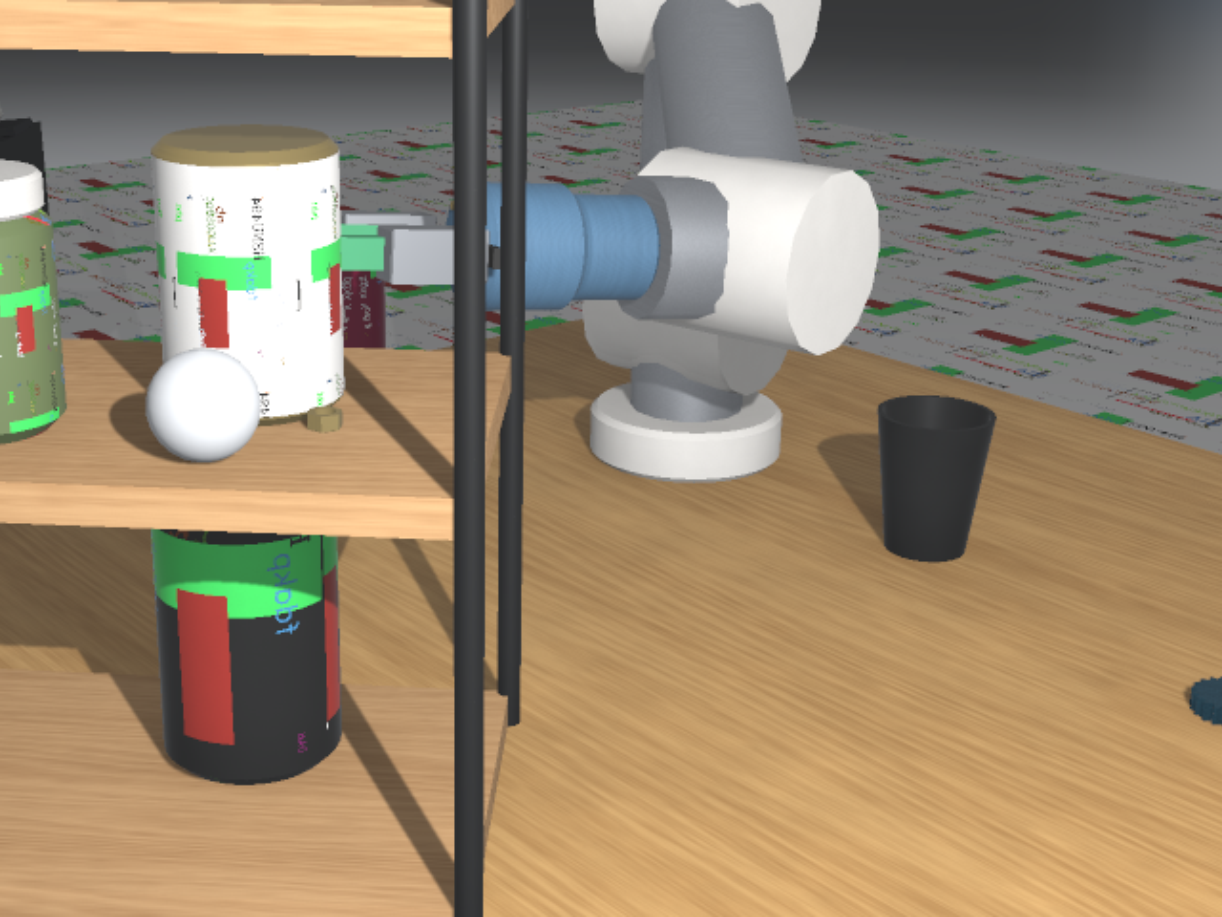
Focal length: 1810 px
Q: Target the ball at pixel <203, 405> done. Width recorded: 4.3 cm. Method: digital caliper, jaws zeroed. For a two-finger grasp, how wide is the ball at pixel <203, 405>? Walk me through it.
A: True size = 4.3 cm (as stated)
So the width is 4.3 cm.
